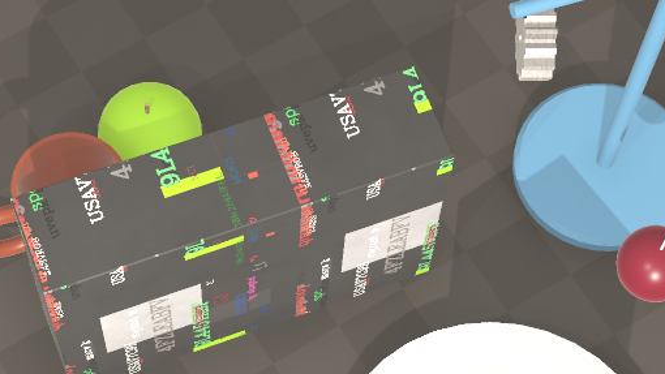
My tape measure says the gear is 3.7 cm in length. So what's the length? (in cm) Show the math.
True span ~ 3.7 cm (given)
There's nothing to calculate: the length is 3.7 cm.
